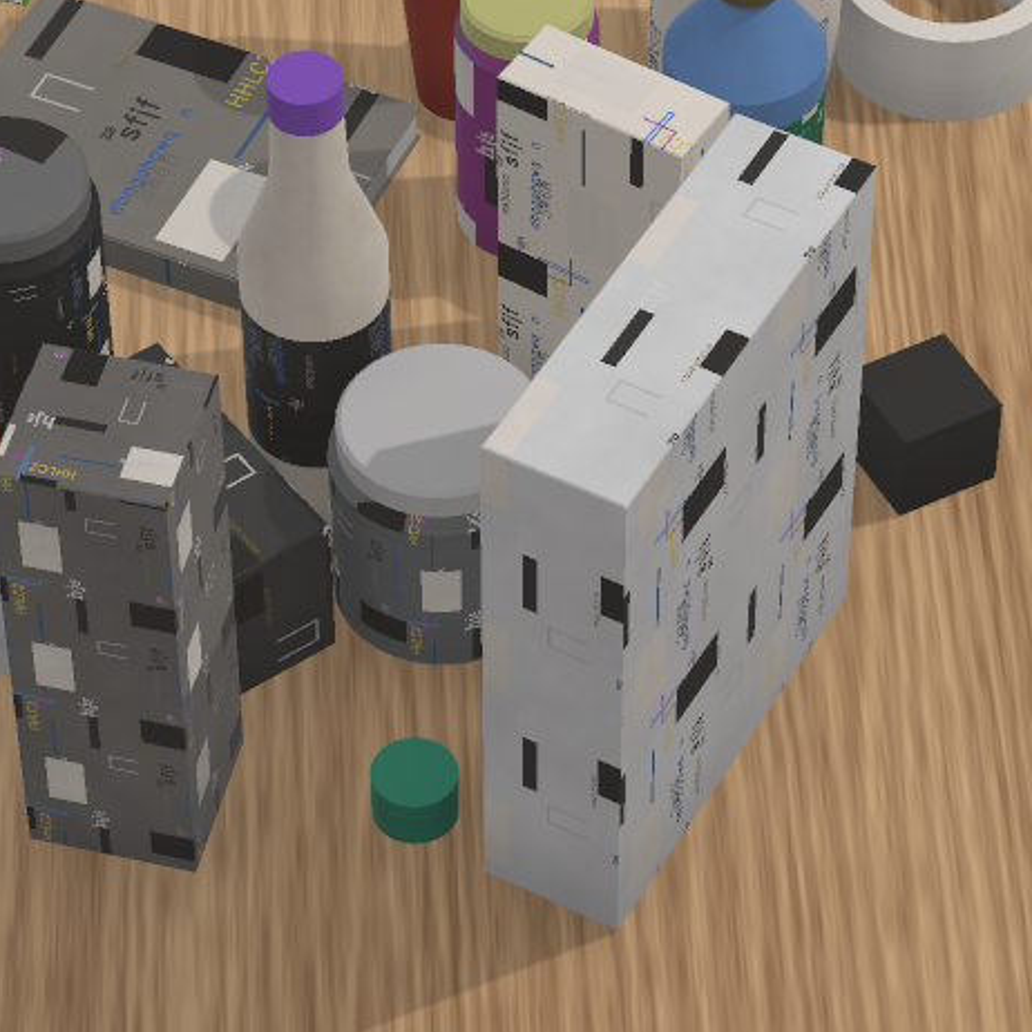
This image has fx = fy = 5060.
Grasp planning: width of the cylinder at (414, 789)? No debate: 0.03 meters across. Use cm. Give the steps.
Physical size = 3.0 cm (as stated)
There's nothing to calculate: the width is 3.0 cm.
